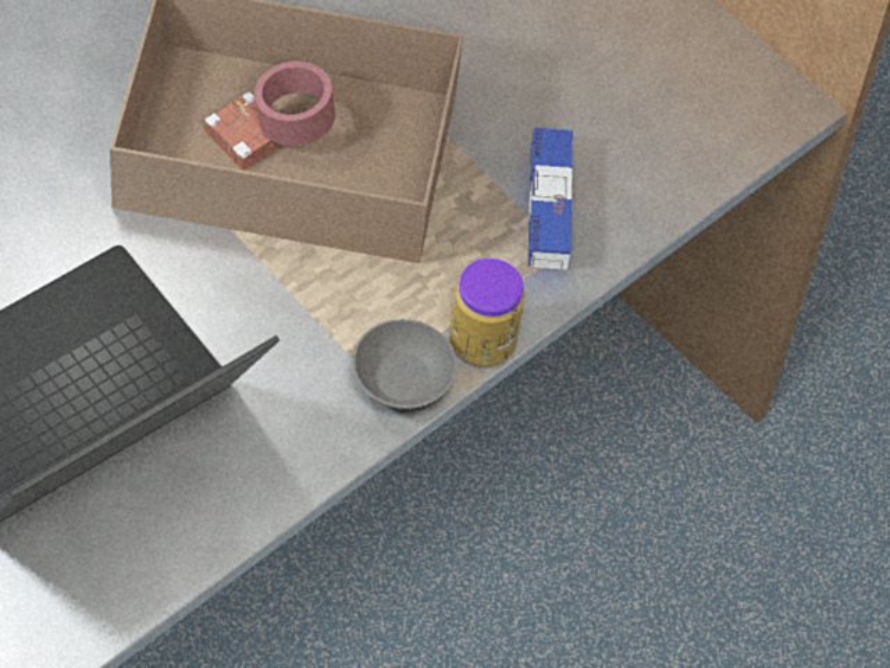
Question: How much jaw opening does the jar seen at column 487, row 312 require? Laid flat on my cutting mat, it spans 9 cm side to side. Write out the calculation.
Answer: True size = 9.0 cm (as stated)
There's nothing to calculate: the width is 9.0 cm.
